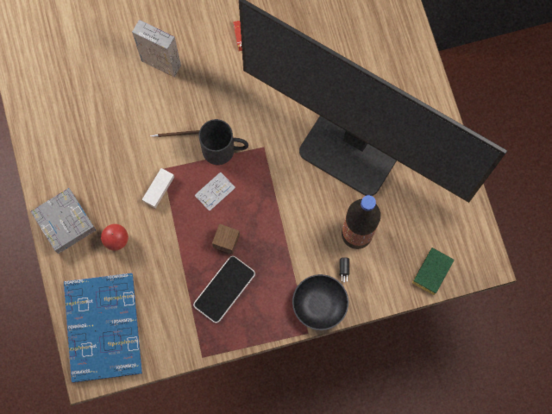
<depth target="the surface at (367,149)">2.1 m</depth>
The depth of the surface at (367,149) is 2.1 m.
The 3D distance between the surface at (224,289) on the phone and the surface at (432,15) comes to 1.2 m.
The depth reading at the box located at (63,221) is 2 m.
